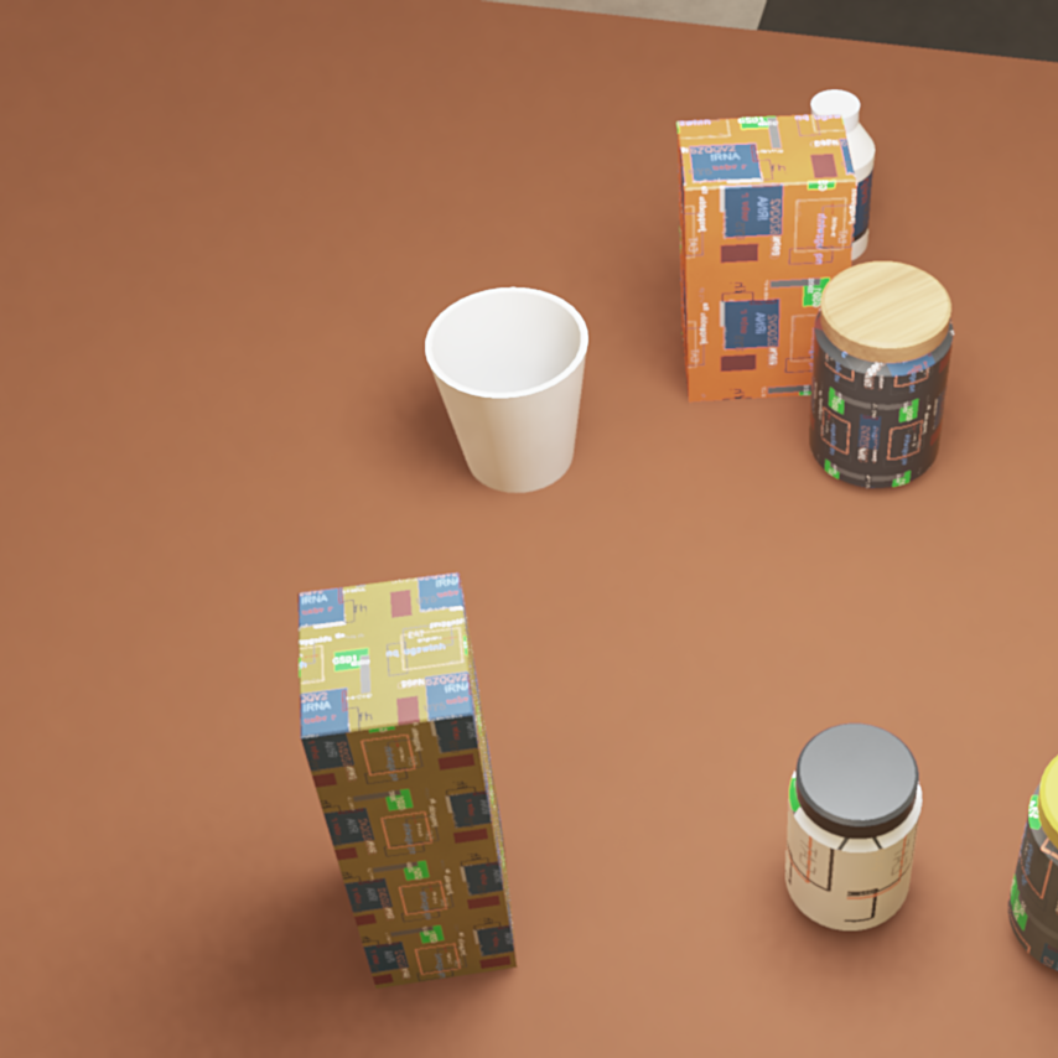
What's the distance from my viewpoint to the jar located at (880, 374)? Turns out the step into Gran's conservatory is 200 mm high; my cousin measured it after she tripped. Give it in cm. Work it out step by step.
Actual size ≈ 13.0 cm
Endpoints: (864, 485), (892, 263)
Apparent size = √((892 − 864)² + (485 − 263)²) = 224 px
Focal length ≈ 1810 px
Depth = focal length × actual size / apparent size = 1810 × 13.0 / 224 = 105.0 cm
